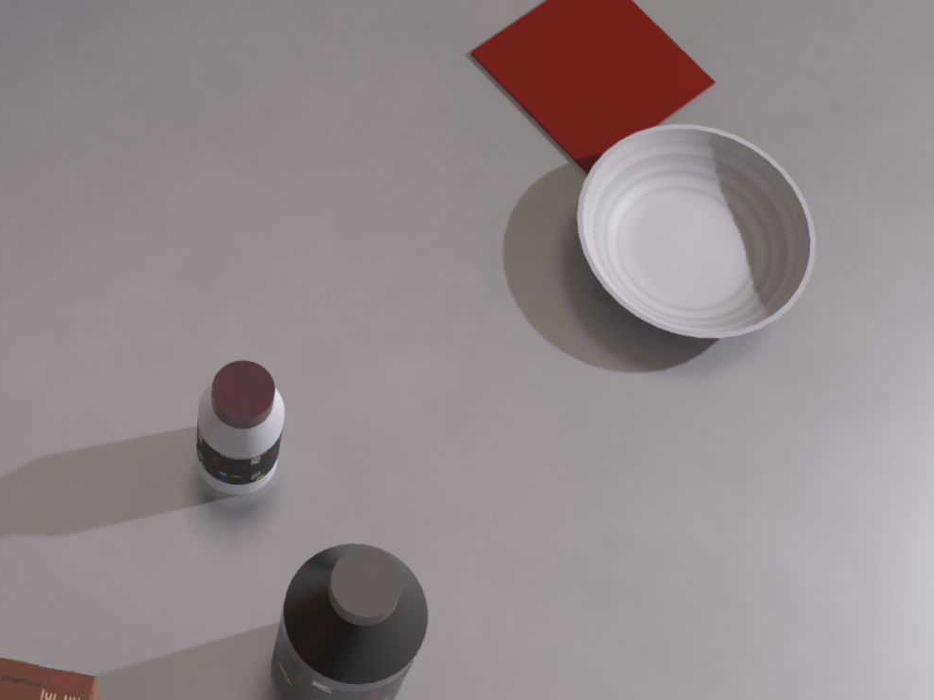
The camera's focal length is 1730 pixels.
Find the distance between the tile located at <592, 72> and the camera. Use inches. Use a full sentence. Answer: Measured from the camera, the tile located at <592, 72> is 39.7 inches away.
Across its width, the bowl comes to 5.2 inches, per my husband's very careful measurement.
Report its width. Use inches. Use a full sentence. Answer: Measured across, the bowl comes to 5.2 inches.
